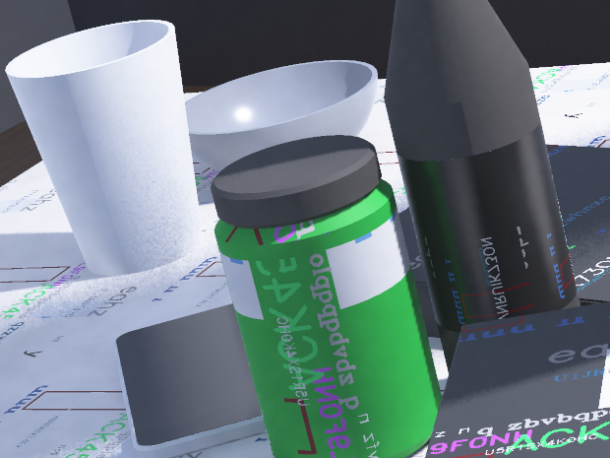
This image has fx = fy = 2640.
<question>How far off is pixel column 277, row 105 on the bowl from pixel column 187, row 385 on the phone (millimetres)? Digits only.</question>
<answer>386</answer>
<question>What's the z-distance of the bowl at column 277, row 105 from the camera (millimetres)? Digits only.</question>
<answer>1542</answer>
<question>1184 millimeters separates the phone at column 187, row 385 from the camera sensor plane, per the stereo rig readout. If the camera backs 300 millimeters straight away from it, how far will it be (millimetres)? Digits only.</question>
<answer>1484</answer>
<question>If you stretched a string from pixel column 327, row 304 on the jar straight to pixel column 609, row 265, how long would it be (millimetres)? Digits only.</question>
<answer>164</answer>
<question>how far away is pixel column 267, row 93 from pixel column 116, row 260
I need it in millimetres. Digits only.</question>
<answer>204</answer>
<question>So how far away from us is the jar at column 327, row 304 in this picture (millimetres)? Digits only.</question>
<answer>1039</answer>
